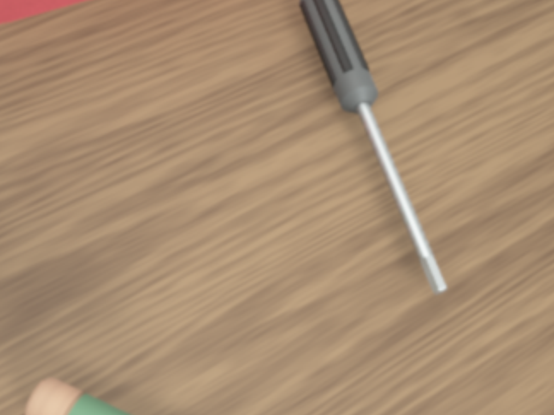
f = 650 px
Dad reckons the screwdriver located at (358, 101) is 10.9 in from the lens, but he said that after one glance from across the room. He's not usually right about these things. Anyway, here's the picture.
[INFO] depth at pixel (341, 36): 8.2 in
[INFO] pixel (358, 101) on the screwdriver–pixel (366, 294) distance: 2.4 in
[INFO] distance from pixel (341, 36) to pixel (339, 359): 4 in
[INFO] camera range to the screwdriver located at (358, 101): 7.9 in
